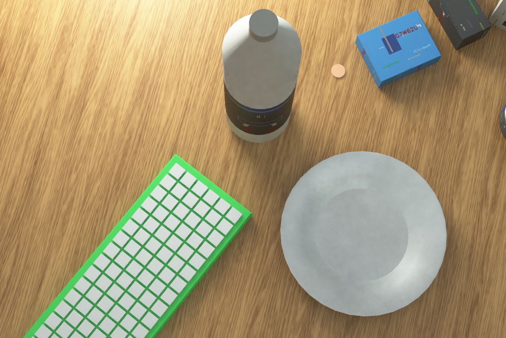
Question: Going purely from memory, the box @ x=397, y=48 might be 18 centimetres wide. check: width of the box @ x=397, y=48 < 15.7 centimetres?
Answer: Yes.

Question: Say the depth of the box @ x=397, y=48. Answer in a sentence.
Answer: In camera coordinates, the box @ x=397, y=48 has a depth of 119.9 centimetres.

